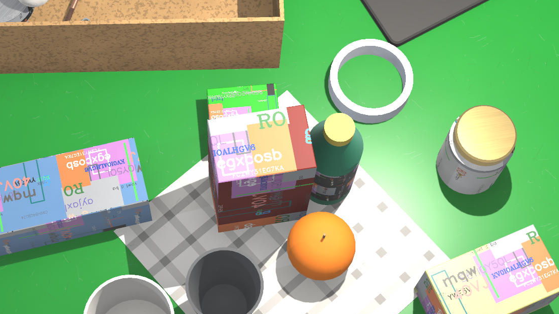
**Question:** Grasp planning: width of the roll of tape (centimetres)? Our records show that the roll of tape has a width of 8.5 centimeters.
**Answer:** 8.5 centimeters

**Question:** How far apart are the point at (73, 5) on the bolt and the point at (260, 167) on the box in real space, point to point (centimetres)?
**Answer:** Roughly 33.7 centimeters

